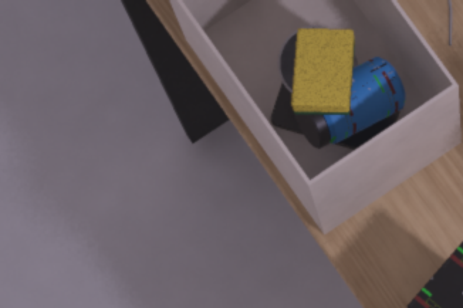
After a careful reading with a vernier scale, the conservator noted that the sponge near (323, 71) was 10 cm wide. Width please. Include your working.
Physical size ≈ 10.0 cm (given)
So the width is 10.0 cm.
